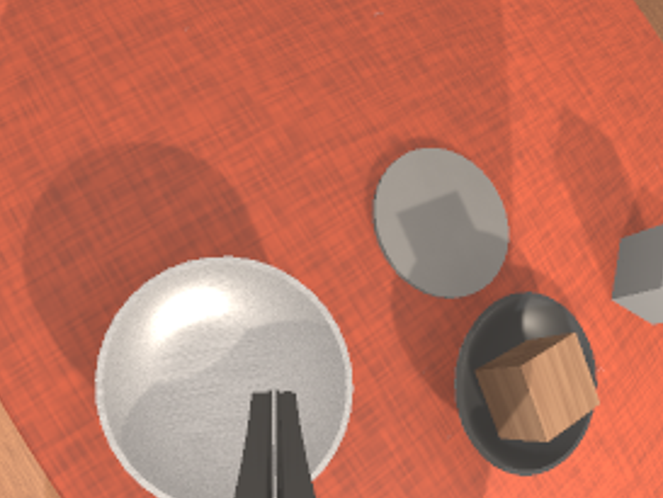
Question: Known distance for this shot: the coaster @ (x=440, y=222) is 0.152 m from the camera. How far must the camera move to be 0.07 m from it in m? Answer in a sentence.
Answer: It works out to 0.082 m.

